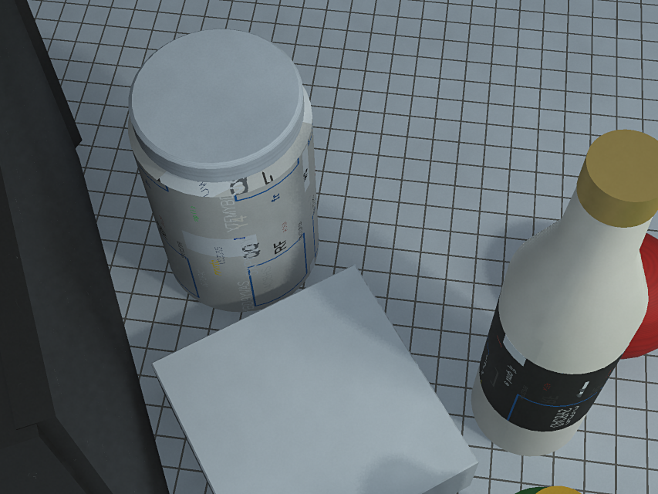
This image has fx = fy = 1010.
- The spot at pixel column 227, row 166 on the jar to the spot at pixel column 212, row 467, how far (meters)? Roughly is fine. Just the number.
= 0.15
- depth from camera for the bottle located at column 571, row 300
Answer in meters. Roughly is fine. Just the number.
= 0.4
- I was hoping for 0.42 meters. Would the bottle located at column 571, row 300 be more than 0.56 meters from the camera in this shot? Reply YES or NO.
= NO.
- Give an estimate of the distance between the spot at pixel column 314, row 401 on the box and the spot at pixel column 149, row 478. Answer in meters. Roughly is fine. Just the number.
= 0.1
